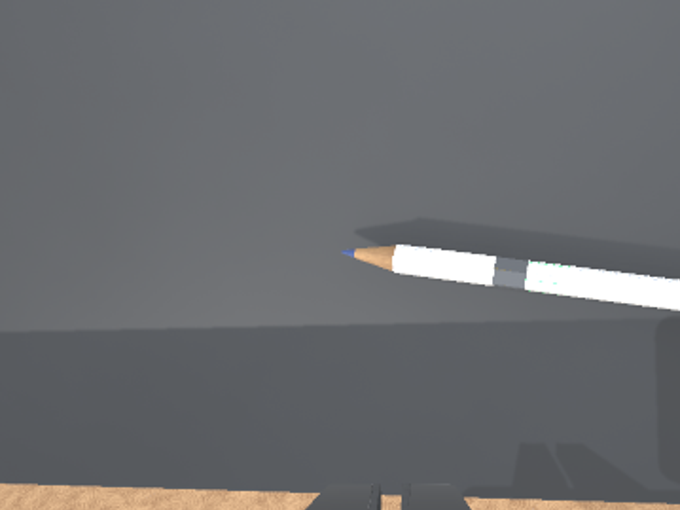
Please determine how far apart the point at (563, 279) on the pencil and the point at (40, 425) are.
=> 20.1 centimeters
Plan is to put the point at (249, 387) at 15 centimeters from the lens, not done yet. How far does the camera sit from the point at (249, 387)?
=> 27 centimeters
